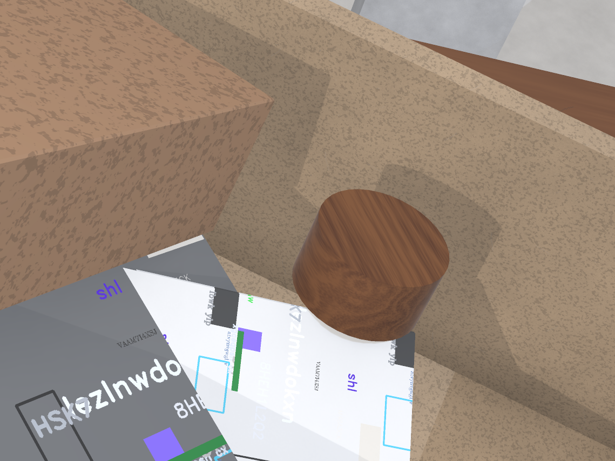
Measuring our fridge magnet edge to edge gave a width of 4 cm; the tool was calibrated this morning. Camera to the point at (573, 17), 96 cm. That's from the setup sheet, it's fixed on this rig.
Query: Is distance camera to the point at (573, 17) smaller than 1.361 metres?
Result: Yep.
